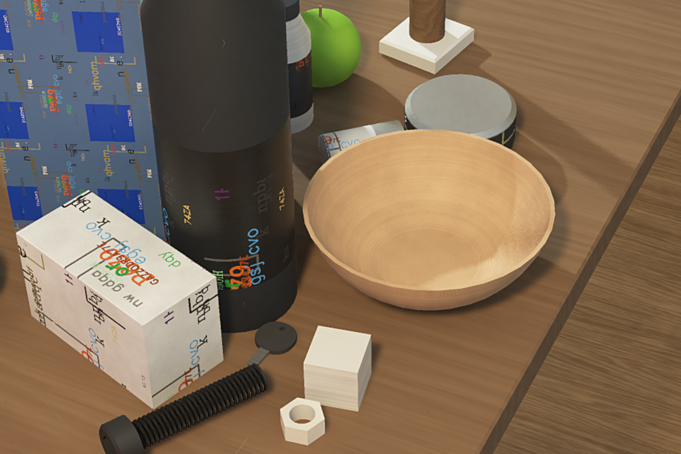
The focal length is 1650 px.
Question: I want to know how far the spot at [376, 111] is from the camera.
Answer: Around 1306 mm.

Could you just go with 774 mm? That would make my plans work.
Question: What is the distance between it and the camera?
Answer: Around 1306 mm.

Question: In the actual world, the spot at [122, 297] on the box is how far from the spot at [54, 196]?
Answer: Around 164 mm.

